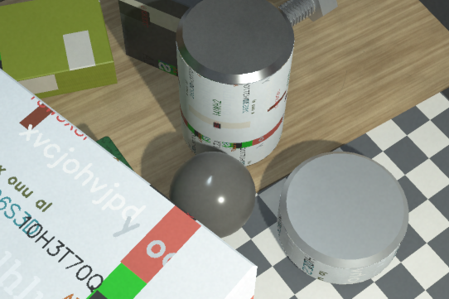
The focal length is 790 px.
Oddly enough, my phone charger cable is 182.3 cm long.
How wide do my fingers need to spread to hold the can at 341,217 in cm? 8.4 centimetres
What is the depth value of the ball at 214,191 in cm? 49.2 centimetres
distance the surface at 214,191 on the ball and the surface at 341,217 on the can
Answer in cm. 8.5 centimetres
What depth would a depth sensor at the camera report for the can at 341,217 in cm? 51.1 centimetres
